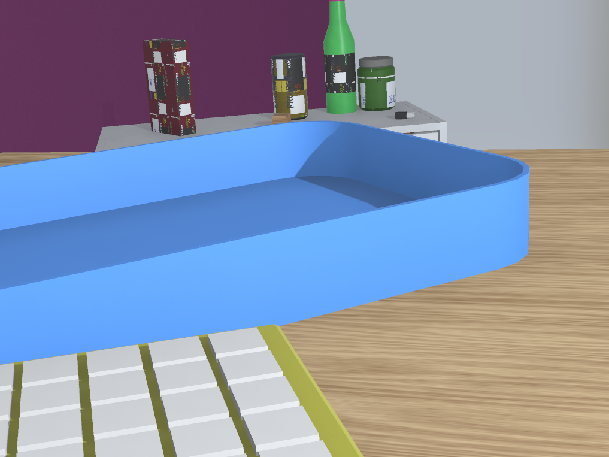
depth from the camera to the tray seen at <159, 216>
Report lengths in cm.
48.4
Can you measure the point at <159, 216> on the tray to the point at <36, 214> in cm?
6.6
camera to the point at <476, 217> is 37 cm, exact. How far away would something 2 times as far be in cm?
74
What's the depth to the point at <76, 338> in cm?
29.7
